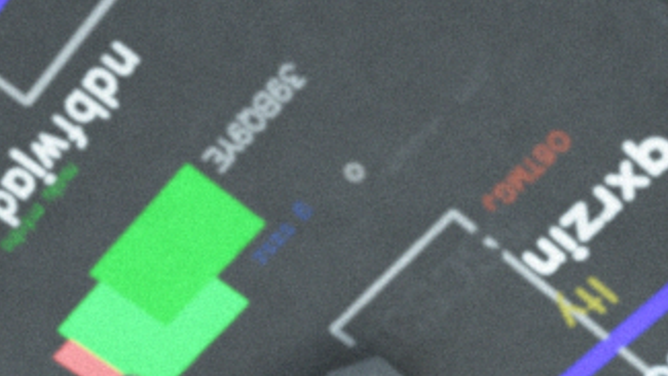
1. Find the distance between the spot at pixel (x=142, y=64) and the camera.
11.1cm from the camera.
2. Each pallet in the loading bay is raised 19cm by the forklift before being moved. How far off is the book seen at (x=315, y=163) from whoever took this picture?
About 11.4cm.
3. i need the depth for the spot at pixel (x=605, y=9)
10.2cm from the camera.
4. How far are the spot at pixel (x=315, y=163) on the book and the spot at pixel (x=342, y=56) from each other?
Estimated: 1.3cm.
